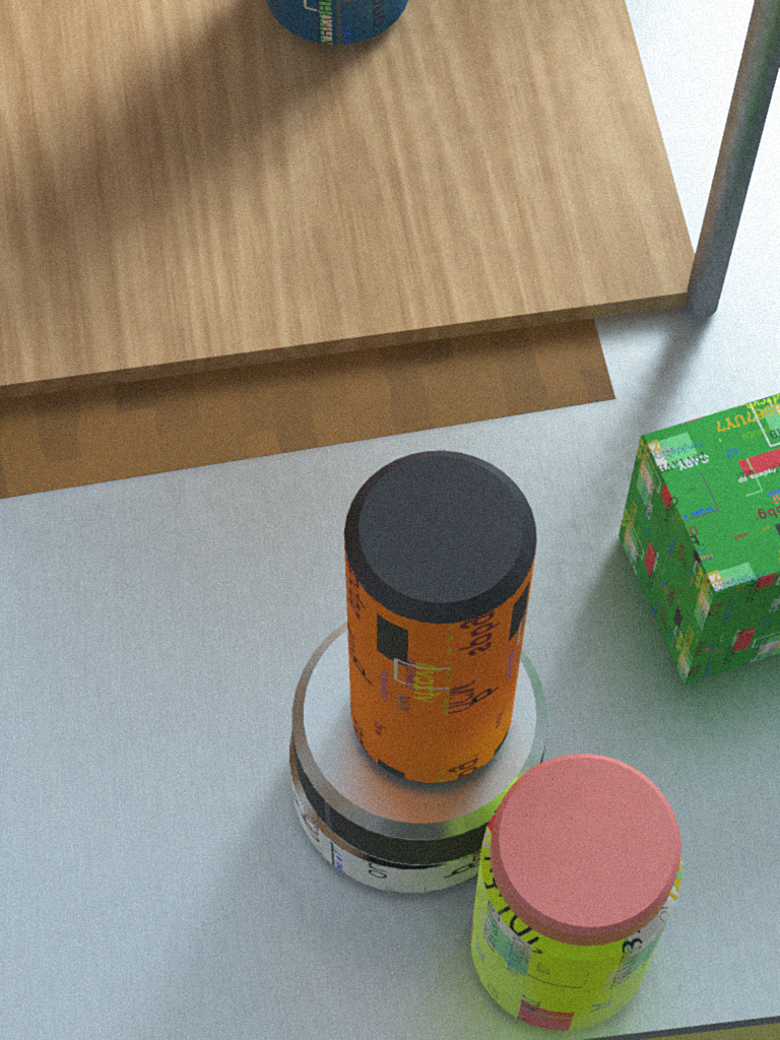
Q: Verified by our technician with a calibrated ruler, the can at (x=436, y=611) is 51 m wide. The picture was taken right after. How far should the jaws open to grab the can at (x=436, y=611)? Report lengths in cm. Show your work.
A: 51 m can't be right, so I'll go by the picture.
Distance ≈ 59.5 cm
Edge pixels: (347, 616), (525, 616)
Size in pixels = 525 - 347 = 178 px
Focal length ≈ 2090 px
Real size = distance × size in pixels / focal length = 59.5 × 178 / 2090 = 5.1 cm
